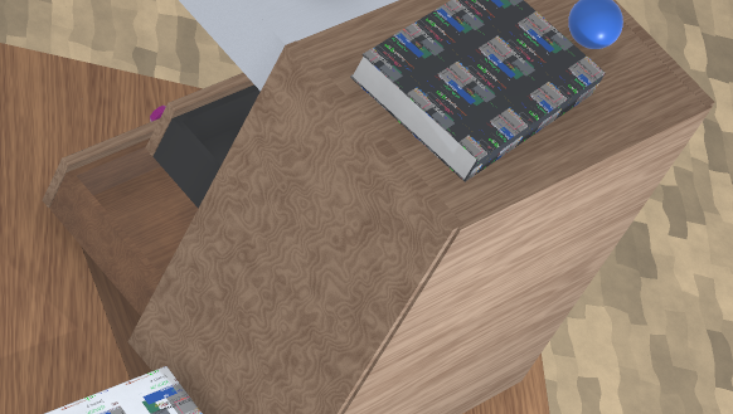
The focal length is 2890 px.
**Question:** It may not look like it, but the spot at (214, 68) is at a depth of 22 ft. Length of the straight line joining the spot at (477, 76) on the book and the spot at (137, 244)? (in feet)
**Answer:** about 2.5 ft

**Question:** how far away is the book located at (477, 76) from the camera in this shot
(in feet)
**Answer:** about 13.1 ft

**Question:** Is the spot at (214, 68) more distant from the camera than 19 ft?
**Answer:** yes

